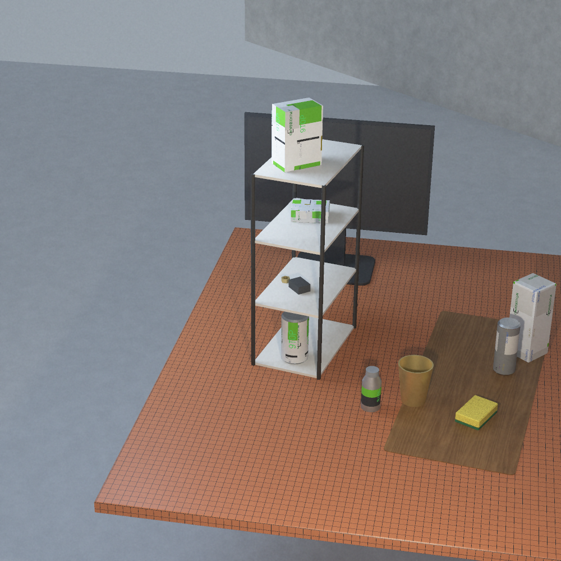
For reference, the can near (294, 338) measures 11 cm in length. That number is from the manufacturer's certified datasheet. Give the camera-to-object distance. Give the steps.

Actual size = 11.0 cm (given)
Edge pixels: (295, 313), (295, 363)
Apparent size = 363 − 313 = 50 px
Focal length ≈ 1220 px
Depth = focal length × actual size / apparent size = 1220 × 11.0 / 50 = 268.4 cm
